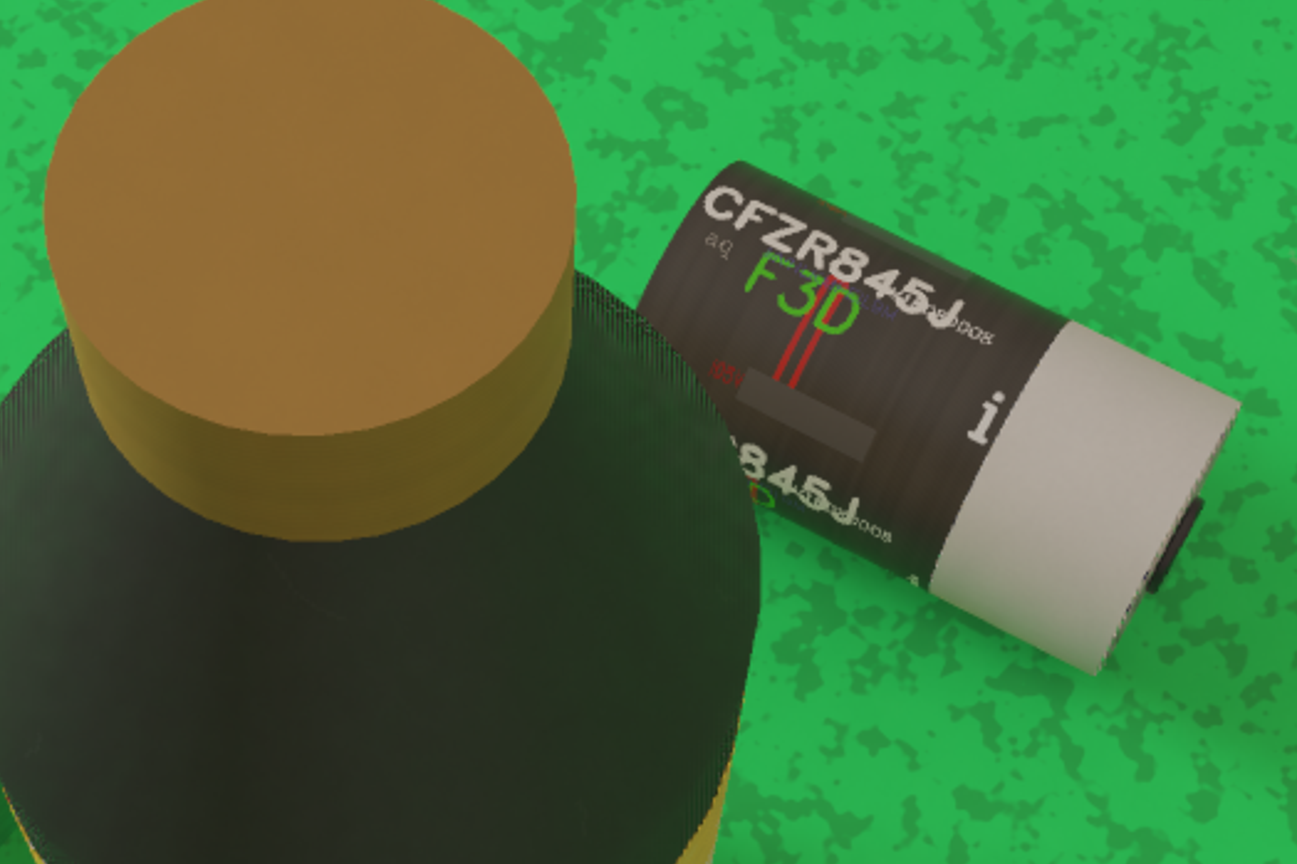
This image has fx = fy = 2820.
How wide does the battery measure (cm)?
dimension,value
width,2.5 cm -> 2.5 cm
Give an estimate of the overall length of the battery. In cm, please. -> Approx. 4.9 cm
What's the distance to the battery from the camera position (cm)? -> Approx. 23 cm
